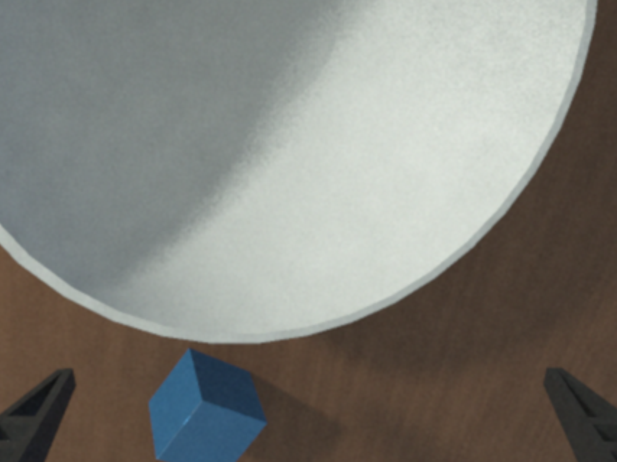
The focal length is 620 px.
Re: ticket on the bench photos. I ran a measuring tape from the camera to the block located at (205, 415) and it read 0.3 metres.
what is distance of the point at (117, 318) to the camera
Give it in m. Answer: 0.212 metres.
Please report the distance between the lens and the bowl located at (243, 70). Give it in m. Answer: 0.261 metres.
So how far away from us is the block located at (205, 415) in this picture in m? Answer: 0.3 metres.
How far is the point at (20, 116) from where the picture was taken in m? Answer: 0.209 metres.
